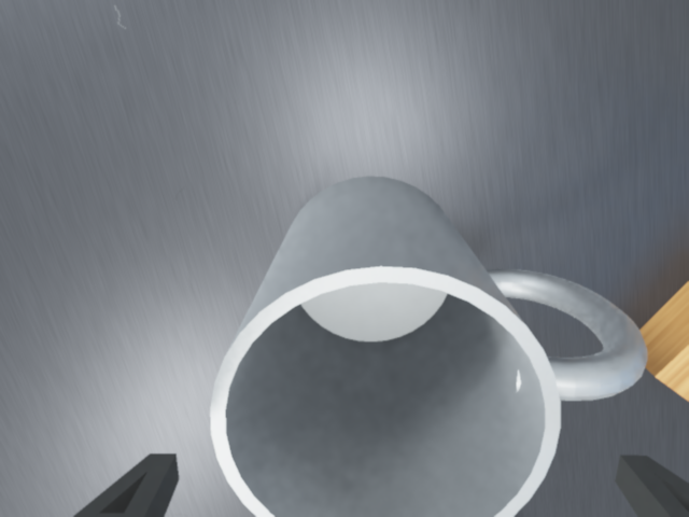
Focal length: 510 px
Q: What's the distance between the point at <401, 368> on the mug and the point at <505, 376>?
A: The Euclidean distance from the point at <401, 368> on the mug to the point at <505, 376> measures 6.1 cm.
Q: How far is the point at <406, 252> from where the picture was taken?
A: The camera sees the point at <406, 252> at a depth of 10.2 cm.
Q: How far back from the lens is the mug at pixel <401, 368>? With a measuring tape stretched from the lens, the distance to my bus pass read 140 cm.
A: The camera is separated from the mug at pixel <401, 368> by 18.6 cm.
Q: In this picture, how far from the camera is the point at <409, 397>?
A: Measured from the camera, the point at <409, 397> is 16.8 cm away.
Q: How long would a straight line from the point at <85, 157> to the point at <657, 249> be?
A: The 3D distance between the point at <85, 157> and the point at <657, 249> comes to 22.6 cm.
